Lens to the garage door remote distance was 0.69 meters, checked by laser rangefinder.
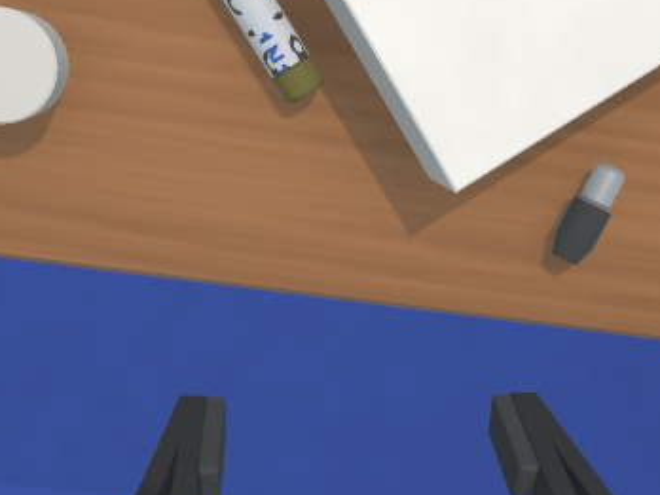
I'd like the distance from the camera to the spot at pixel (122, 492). ~1.077 meters
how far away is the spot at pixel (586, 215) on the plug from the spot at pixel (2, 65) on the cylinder ~0.189 meters
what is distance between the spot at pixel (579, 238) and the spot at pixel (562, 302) ~0.029 meters
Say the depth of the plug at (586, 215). ~0.291 meters
